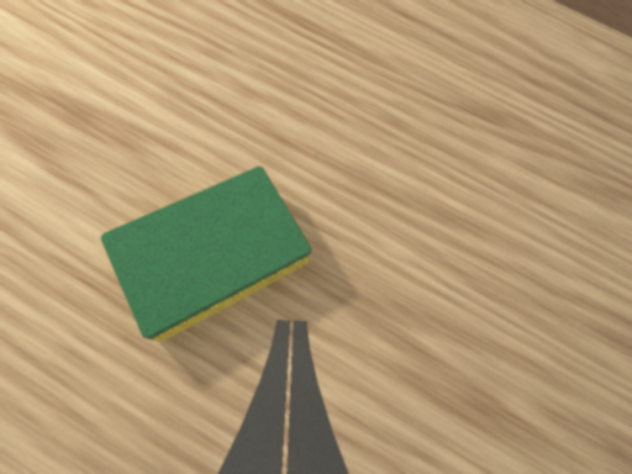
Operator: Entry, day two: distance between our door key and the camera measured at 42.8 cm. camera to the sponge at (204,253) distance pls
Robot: 19.5 cm
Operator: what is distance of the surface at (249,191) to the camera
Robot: 21.1 cm
